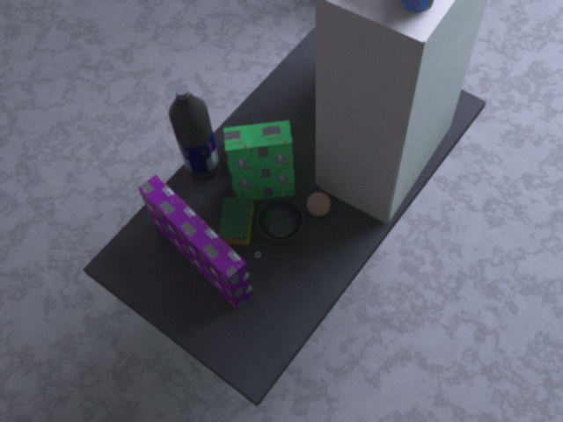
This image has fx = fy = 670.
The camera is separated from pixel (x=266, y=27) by 111.1 inches.
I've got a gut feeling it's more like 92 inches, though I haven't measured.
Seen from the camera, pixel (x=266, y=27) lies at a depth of 111.1 inches.
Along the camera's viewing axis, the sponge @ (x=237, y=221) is 62.2 inches out.
